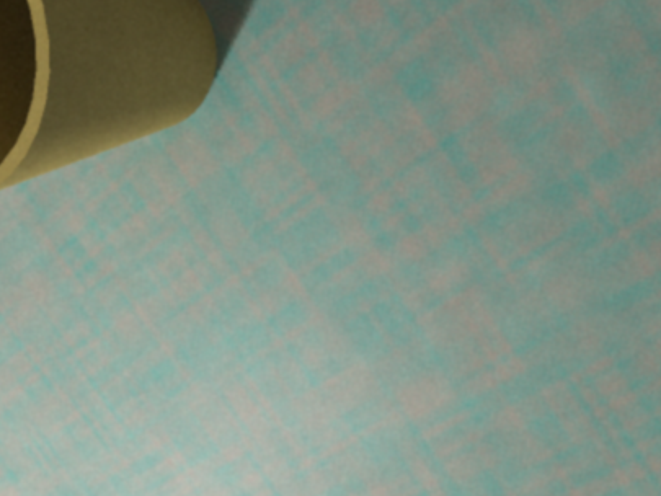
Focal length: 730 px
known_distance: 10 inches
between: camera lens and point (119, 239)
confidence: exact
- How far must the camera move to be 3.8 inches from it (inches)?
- Going by the figure you gave, it's 6.2 inches.
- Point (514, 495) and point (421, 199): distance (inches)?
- I get 3.9 inches.
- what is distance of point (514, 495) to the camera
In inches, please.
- The camera is 9.1 inches from point (514, 495).
